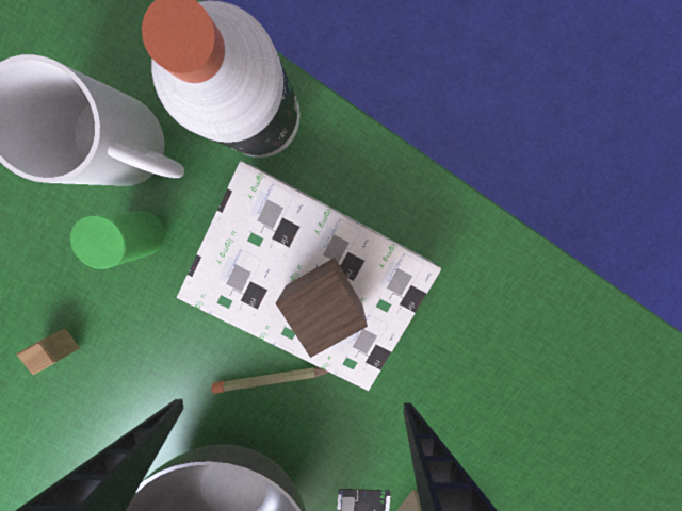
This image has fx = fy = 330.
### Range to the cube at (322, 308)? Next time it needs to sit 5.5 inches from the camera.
8.8 inches

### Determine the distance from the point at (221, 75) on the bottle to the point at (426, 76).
33.7 inches

